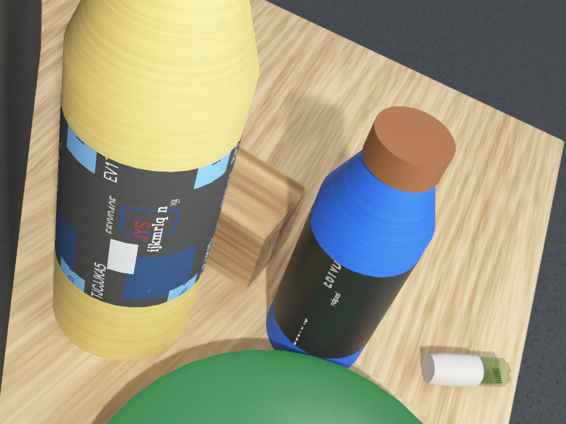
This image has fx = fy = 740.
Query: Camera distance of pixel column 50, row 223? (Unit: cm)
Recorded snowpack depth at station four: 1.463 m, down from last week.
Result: 35 cm.
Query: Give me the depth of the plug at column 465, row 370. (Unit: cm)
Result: 33.6 cm.
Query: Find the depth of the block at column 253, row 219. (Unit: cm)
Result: 32.7 cm.
